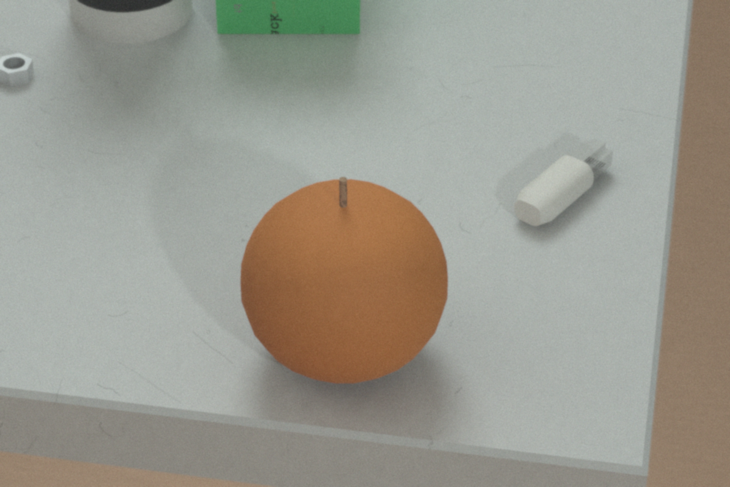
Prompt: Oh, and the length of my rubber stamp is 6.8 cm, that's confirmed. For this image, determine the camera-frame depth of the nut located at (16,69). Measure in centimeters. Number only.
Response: 77.8

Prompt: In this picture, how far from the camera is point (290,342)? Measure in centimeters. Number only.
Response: 61.6

